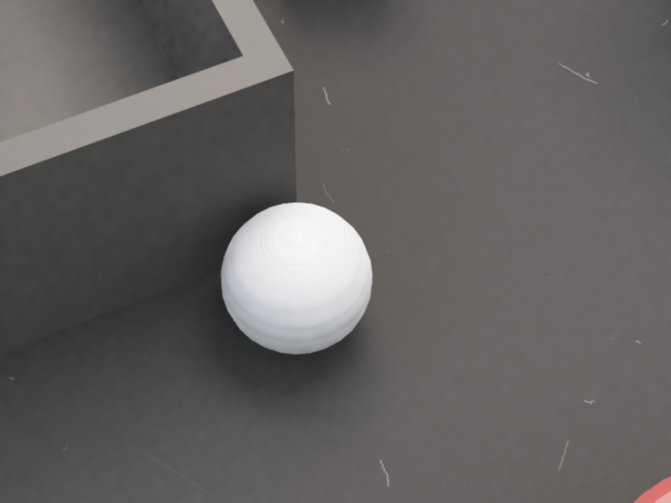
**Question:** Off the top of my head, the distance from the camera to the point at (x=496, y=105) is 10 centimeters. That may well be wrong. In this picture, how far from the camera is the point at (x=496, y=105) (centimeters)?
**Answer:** 47.9 centimeters

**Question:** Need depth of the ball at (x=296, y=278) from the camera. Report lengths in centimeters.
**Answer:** 40.2 centimeters

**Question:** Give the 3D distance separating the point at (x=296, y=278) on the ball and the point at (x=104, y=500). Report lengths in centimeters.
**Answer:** 7.6 centimeters

